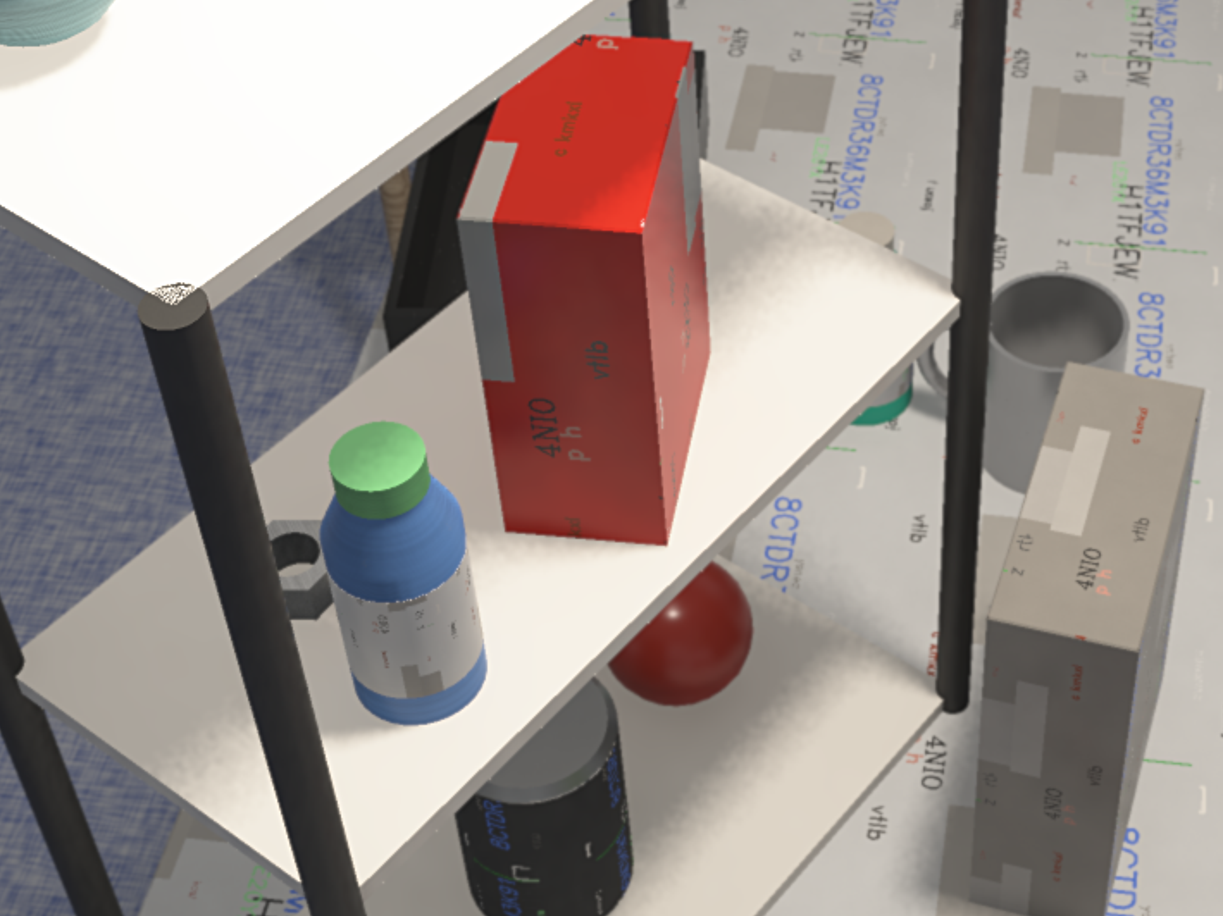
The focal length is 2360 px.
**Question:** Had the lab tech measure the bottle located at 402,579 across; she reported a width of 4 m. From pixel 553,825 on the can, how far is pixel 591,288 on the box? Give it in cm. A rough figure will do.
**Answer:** Approx. 30 centimeters.

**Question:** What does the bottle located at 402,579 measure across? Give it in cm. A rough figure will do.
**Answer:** It looks closer to 4 centimeters, so I'd double-check that 4 m.

